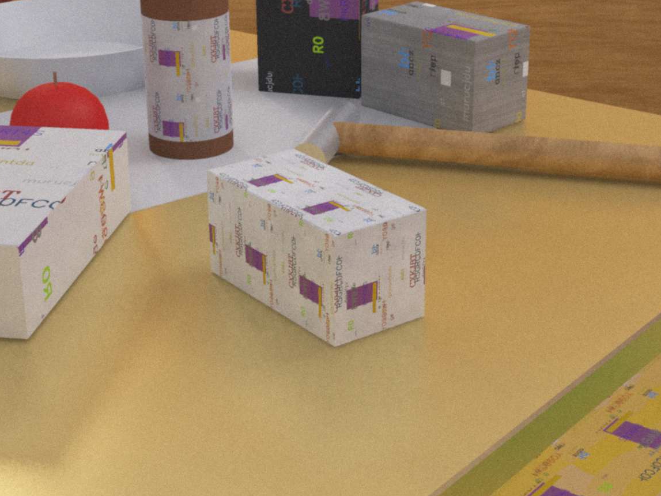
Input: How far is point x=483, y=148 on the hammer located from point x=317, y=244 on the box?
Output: 12.1 in
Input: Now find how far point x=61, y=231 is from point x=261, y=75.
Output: 17.2 in
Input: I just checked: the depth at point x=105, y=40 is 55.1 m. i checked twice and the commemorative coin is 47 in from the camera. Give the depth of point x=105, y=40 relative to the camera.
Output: That 55.1 m doesn't fit this picture. I'd estimate 55.1 in.
